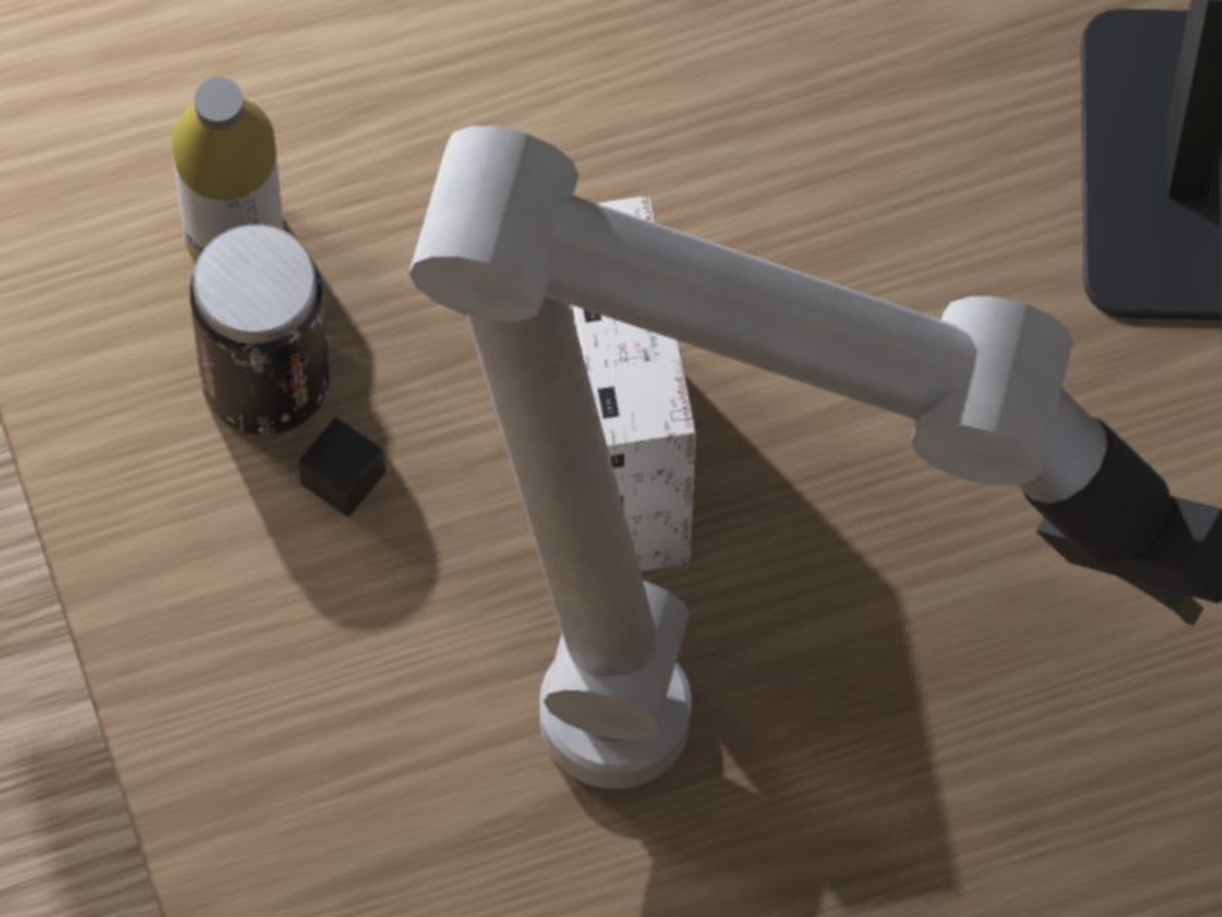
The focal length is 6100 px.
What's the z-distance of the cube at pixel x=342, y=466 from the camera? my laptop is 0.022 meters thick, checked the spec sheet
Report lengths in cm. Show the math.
Physical size ≈ 4.6 cm
Edge pixels: (313, 443), (370, 490)
Apparent size = √((370 - 313)² + (490 - 443)²) = 74 px
Distance = focal length · physical size / apparent size = 6100 · 4.6 / 74 = 379.2 cm
